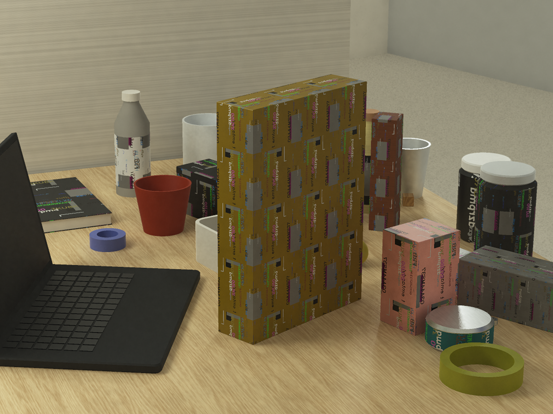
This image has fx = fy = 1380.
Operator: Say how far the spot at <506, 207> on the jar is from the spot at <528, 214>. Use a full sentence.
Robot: As the crow flies, the spot at <506, 207> on the jar to the spot at <528, 214> is 0.04 meters.
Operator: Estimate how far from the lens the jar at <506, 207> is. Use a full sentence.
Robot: The distance from the camera to the jar at <506, 207> is 1.93 meters.
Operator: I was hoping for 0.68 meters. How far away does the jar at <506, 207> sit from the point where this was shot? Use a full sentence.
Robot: The distance between the lens and the jar at <506, 207> is 1.93 meters.
